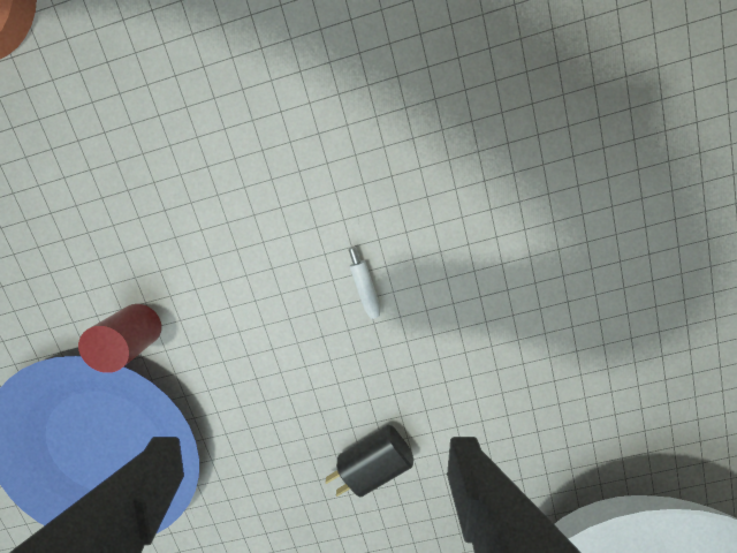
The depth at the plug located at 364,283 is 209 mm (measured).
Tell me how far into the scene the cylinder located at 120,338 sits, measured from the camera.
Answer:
195 mm
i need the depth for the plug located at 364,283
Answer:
209 mm
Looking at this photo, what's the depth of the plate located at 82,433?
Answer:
239 mm
